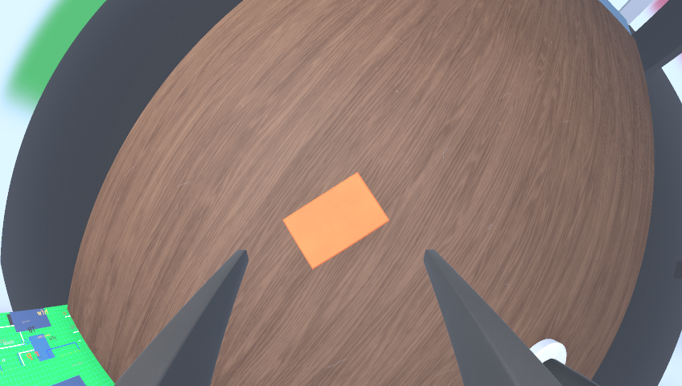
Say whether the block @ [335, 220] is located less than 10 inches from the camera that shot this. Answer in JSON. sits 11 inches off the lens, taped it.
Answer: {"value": false}
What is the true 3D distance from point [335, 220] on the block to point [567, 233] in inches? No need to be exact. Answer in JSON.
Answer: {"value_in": 16}
